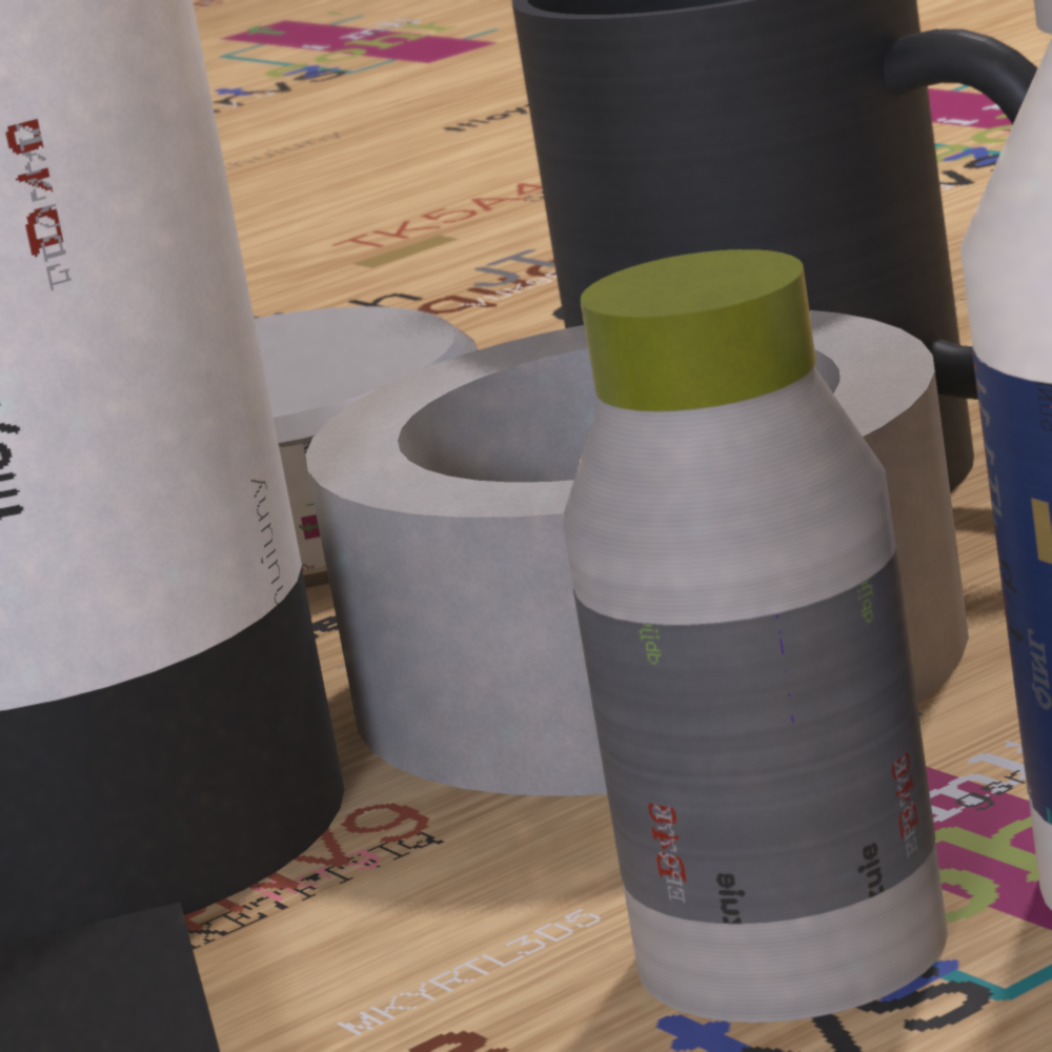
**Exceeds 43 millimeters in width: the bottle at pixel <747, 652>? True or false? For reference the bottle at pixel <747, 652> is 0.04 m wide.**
false

